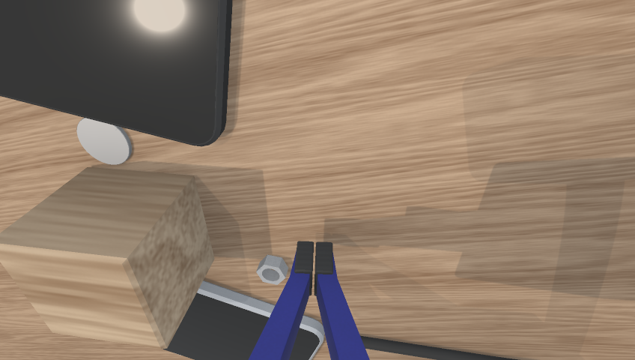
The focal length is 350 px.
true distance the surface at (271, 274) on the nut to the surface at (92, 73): 11.5 centimeters
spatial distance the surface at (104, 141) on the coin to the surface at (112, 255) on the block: 5.8 centimeters
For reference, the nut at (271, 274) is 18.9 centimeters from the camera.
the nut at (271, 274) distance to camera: 18.9 centimeters
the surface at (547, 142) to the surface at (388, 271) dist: 9.2 centimeters
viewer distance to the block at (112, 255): 12 centimeters
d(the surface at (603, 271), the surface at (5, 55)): 26.5 centimeters
